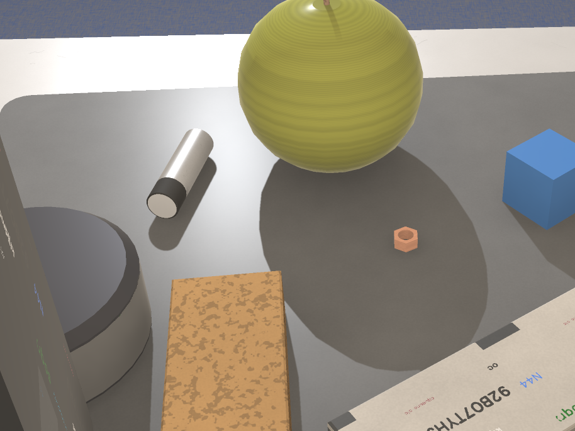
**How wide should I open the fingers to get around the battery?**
about 14 millimeters

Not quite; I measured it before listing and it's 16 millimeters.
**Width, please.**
16 millimeters

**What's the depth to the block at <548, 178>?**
about 456 millimeters

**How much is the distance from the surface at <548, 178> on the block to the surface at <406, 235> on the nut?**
about 73 millimeters

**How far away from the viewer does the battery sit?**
about 488 millimeters

